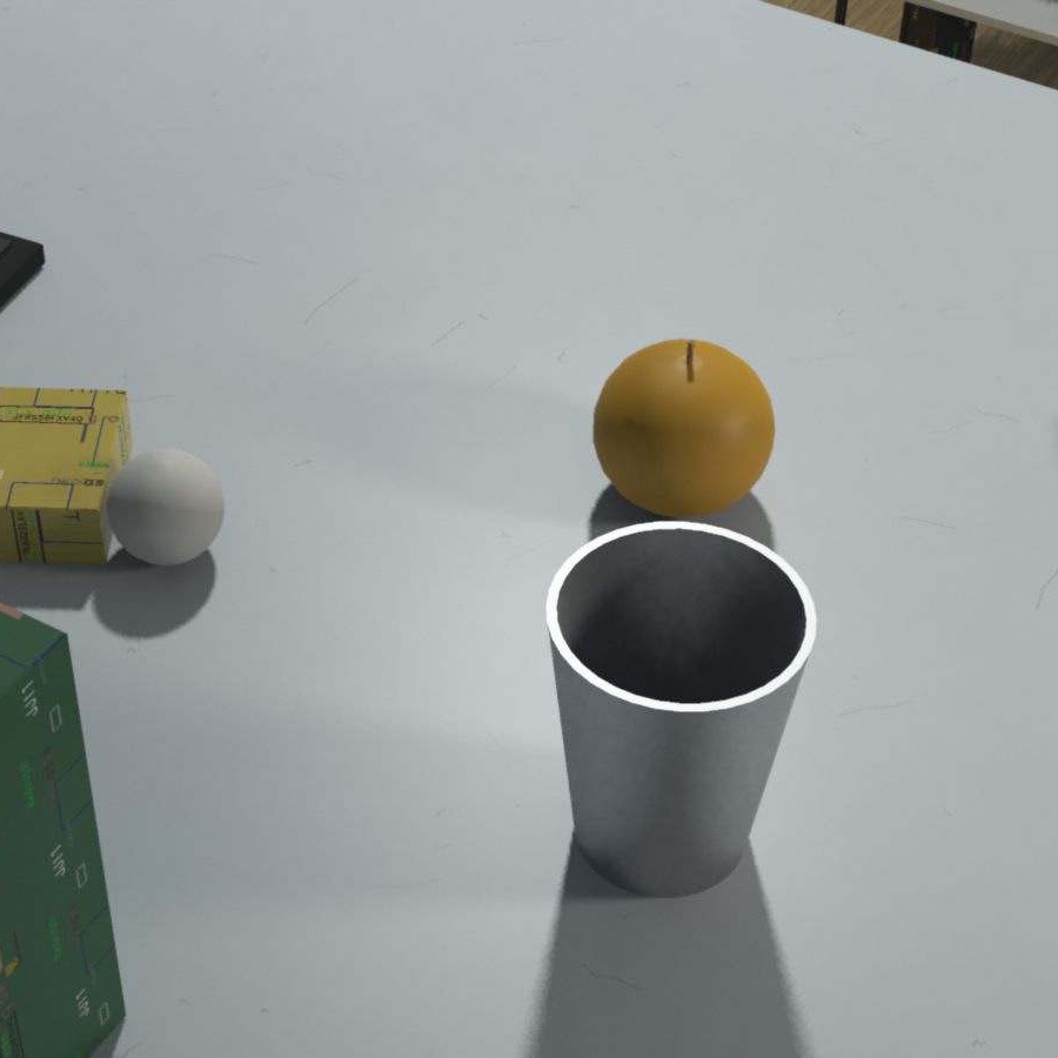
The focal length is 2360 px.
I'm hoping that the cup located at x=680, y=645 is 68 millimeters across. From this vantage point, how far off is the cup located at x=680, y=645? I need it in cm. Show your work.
Physical span ~ 7.7 cm
Opposite edges: (554, 670), (779, 743)
Apparent span = sqrt((779 - 554)**2 + (743 - 670)**2) = 237 px
Distance = focal length * physical span / apparent span = 2360 * 7.7 / 237 = 76.7 cm
